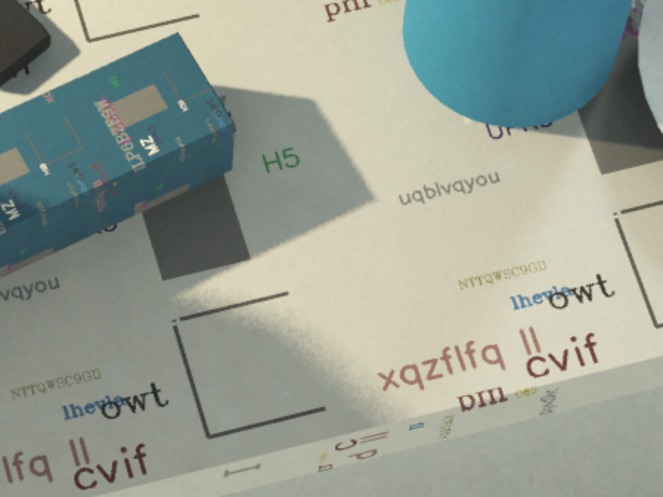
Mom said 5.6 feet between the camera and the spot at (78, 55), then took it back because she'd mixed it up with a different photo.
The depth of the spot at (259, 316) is 4.1 feet.
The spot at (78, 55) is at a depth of 4.3 feet.
